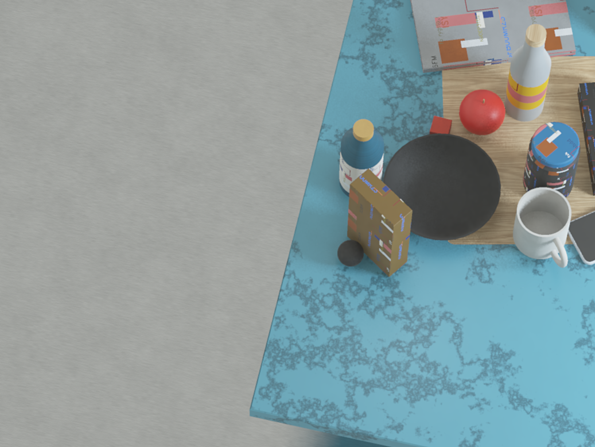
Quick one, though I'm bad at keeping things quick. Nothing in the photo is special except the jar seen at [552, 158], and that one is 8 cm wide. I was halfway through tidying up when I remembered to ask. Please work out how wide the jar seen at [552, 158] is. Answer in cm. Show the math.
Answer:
Real span ≈ 8.0 cm (given)
No estimate is needed, so the answer is 8.0 cm.
